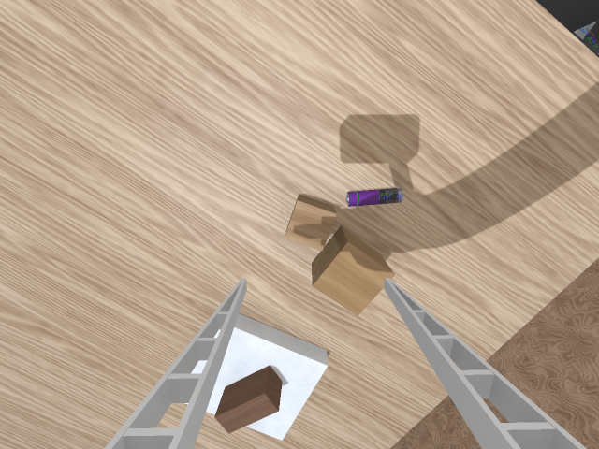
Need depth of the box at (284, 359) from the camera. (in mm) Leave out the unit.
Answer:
280
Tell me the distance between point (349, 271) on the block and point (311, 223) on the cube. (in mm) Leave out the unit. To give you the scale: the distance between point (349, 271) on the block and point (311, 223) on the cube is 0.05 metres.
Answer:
50
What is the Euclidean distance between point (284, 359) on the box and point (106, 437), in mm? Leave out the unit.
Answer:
277
